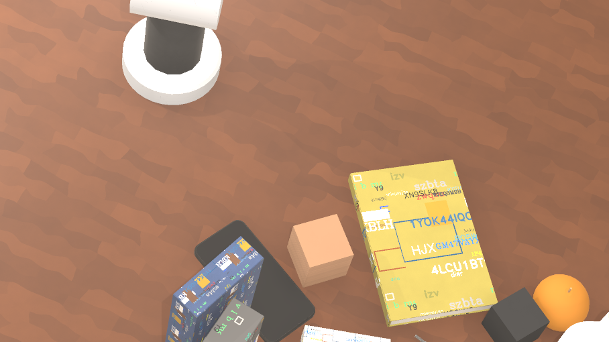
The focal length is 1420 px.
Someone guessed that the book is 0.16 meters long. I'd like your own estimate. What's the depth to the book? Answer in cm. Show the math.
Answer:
True size ≈ 20.5 cm
Edge pixels: (402, 166), (443, 317)
Size in the image = √((443 - 402)² + (317 - 166)²) = 156 px
Depth = focal length · true size / size in the image = 1420 · 20.5 / 156 = 186.6 cm
